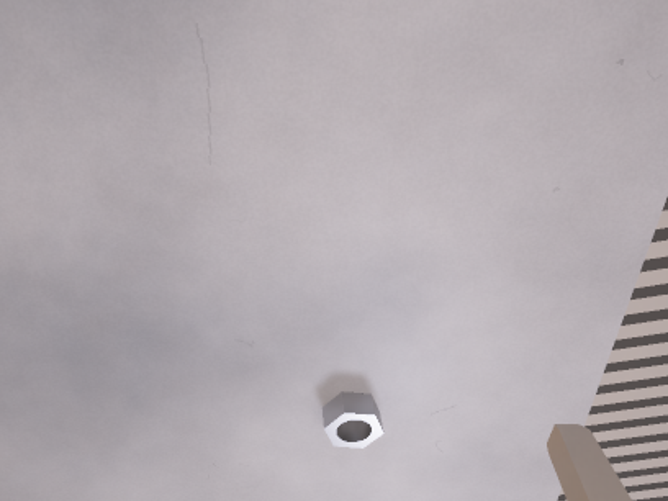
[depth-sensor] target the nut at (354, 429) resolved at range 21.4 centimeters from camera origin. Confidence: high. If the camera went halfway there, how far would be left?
10.7 centimeters

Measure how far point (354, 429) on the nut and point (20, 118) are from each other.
13.2 centimeters

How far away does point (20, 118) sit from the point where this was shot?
14.5 centimeters

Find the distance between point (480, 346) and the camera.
20.1 centimeters

